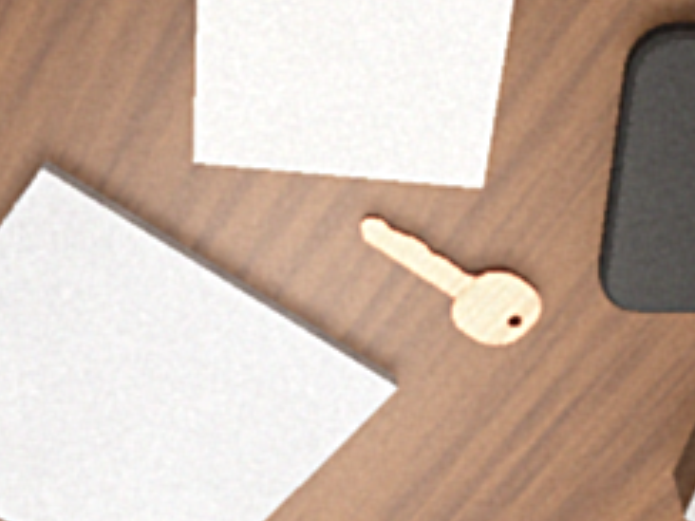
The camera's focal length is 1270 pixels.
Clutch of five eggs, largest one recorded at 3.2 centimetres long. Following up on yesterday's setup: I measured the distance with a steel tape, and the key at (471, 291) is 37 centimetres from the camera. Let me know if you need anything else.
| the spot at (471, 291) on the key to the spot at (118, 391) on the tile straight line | 11 centimetres |
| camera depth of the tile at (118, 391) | 39 centimetres |
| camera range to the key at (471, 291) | 37 centimetres |
